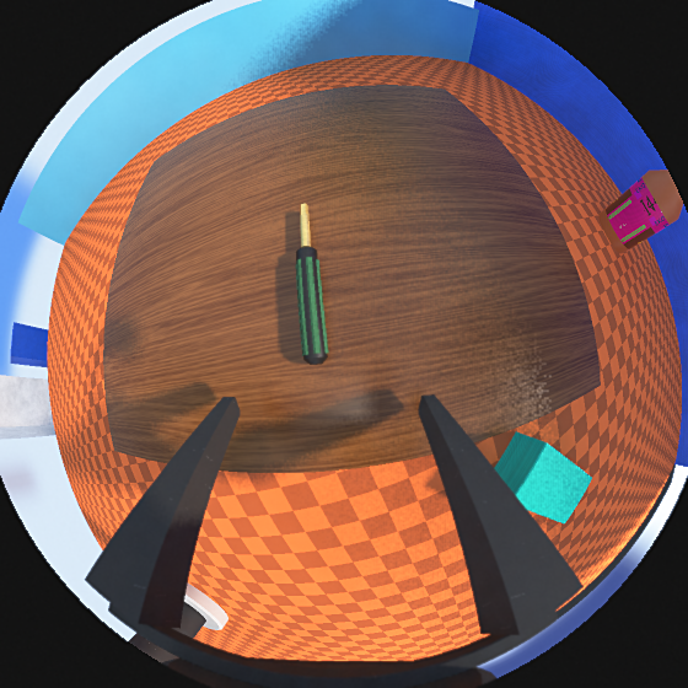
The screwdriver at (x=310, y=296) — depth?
Looks like 11.5 centimeters.

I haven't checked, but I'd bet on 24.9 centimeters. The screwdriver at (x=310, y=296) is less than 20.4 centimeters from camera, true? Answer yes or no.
yes

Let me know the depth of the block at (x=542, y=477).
I'd say 7.4 centimeters.

